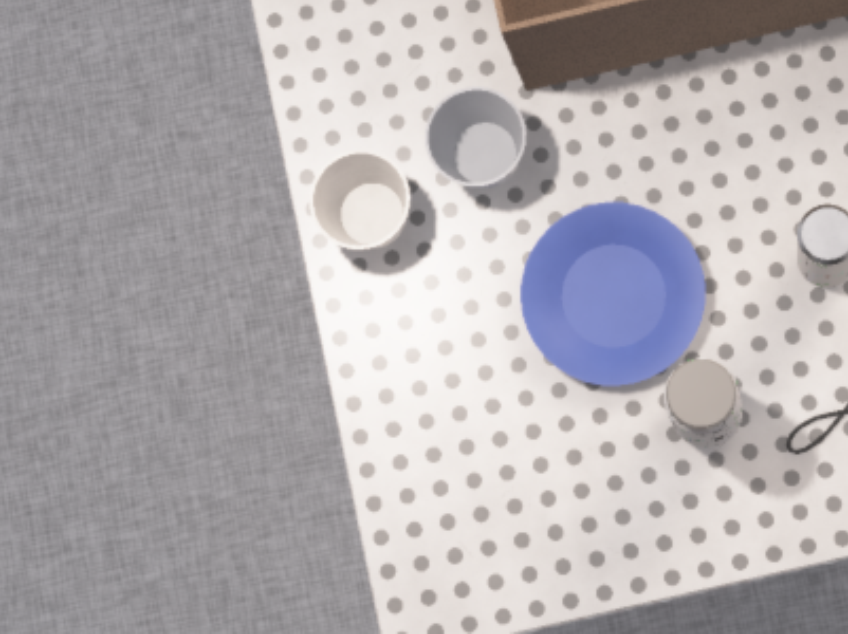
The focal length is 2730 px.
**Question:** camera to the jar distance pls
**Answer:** around 2.31 m

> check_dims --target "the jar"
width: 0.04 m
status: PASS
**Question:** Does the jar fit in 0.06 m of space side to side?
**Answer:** yes

